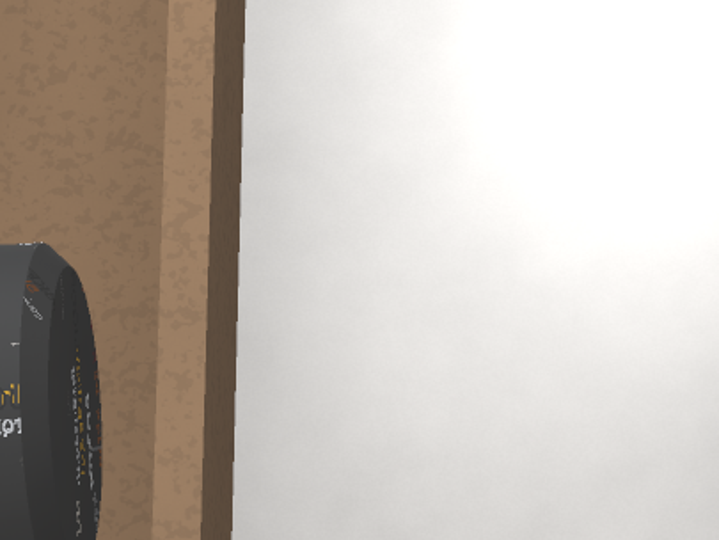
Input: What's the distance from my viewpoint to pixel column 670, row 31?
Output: 2.05 m
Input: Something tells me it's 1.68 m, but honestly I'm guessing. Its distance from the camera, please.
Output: 2.05 m
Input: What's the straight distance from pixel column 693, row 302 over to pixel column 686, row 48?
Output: 0.08 m
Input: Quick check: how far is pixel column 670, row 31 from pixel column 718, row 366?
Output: 0.11 m
